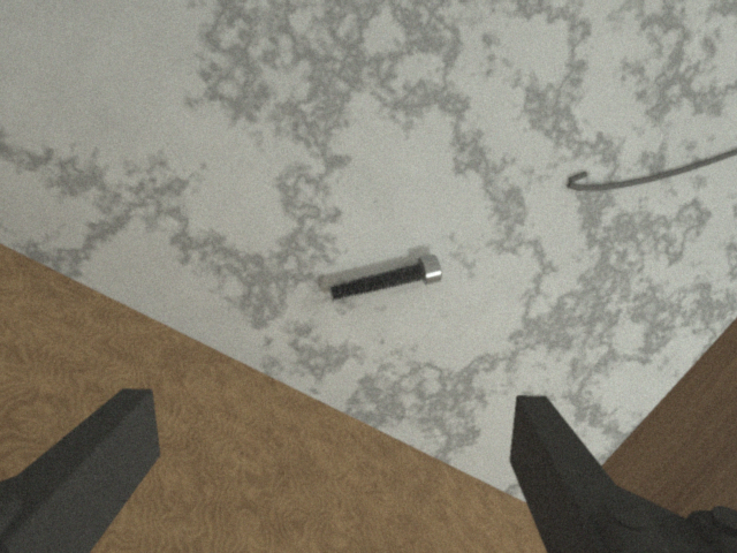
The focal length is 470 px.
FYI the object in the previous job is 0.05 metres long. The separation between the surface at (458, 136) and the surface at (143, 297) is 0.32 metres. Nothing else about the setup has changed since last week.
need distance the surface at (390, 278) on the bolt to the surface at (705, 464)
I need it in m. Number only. 1.86
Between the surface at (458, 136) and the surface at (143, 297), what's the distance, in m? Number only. 0.32
